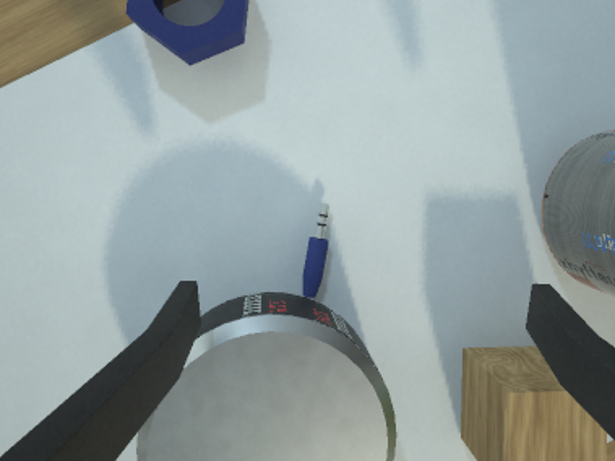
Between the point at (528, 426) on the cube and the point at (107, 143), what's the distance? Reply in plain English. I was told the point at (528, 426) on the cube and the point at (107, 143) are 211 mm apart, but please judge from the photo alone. They're about 177 mm apart.
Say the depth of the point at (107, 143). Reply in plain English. Roughly 180 mm.
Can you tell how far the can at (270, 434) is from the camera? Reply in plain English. 165 mm.
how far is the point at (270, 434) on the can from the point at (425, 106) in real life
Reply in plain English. Roughly 130 mm.
